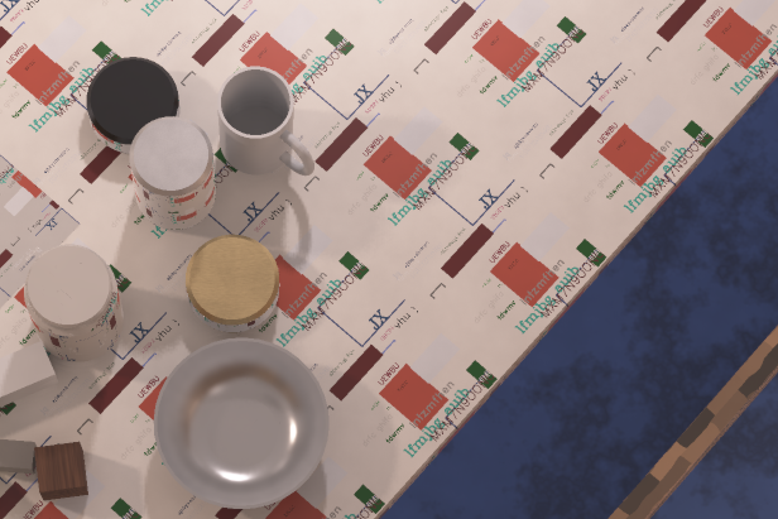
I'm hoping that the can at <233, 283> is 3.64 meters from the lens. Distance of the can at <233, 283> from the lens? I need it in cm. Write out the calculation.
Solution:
True size ≈ 8.3 cm
Edge pixels: (186, 283), (278, 283)
Size in pixels = 278 - 186 = 92 px
Focal length ≈ 2430 px
Depth = focal length · true size / size in pixels = 2430 · 8.3 / 92 = 219.2 cm
